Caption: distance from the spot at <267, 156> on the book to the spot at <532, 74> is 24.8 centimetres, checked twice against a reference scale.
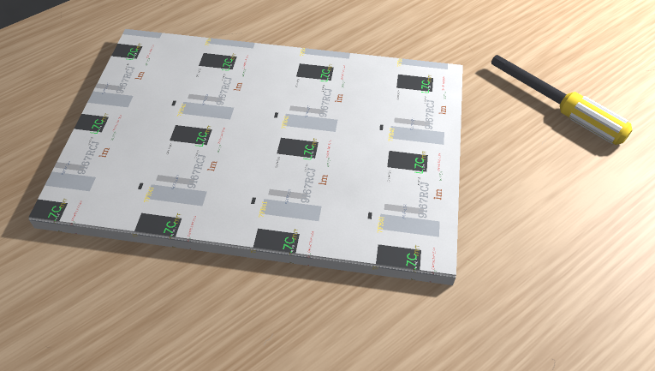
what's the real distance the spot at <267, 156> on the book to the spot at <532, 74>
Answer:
24.8 centimetres
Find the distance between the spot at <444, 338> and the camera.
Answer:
43 centimetres
